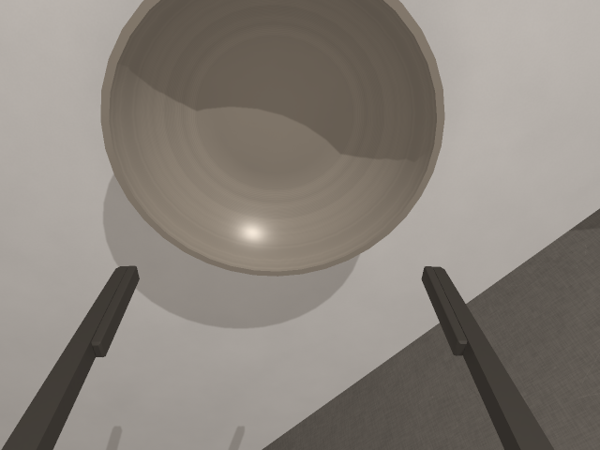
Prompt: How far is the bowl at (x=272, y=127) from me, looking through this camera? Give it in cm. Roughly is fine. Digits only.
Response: 19

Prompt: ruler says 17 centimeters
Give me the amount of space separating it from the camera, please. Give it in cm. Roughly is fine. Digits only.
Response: 17

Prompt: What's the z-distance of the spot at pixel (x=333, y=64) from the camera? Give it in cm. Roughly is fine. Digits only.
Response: 16

